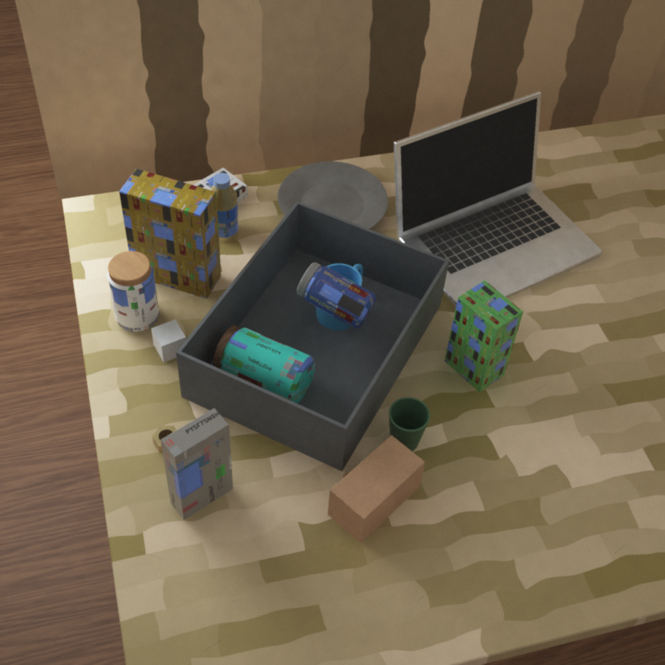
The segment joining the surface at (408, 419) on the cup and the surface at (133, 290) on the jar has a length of 50 cm.
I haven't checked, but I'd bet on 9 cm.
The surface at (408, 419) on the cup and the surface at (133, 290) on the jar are 50 cm apart.
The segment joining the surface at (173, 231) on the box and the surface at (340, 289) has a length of 31 cm.
